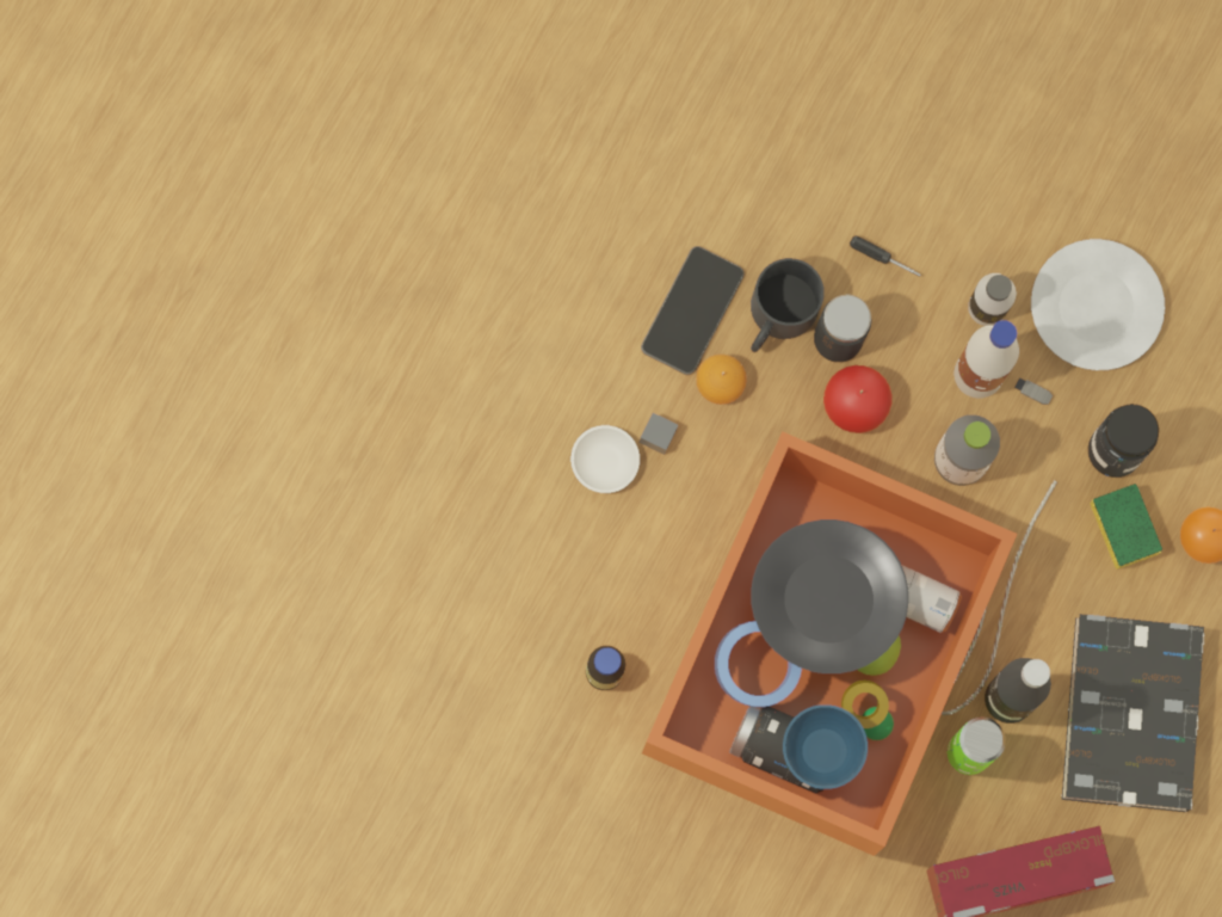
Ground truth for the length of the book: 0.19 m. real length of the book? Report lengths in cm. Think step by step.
Physical size ≈ 19.0 cm, as given
So the length is 19.0 cm.
